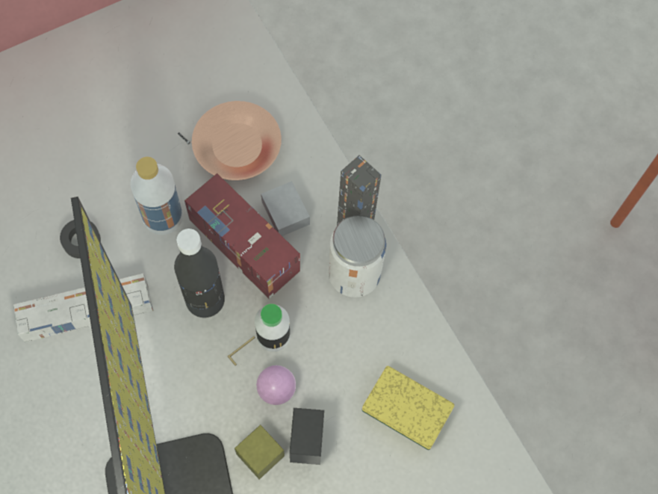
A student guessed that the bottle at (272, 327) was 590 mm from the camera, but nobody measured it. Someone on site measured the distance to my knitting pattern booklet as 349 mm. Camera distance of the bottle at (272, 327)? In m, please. 1.38 metres.
